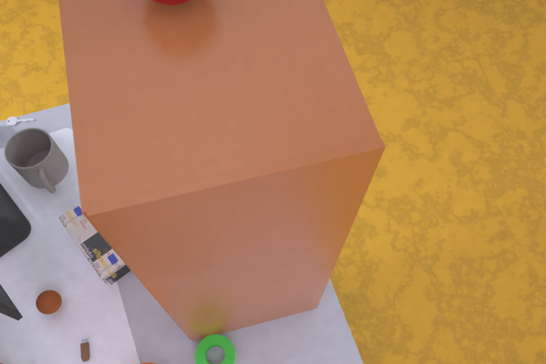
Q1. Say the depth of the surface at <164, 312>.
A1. approx. 86.2 cm

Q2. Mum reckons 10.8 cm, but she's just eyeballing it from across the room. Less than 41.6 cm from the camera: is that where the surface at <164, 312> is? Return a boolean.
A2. false

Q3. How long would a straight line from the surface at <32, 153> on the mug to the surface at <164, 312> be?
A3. approx. 40.9 cm

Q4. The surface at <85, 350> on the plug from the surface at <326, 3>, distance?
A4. approx. 163.6 cm

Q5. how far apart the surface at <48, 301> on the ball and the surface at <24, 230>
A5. approx. 15.8 cm

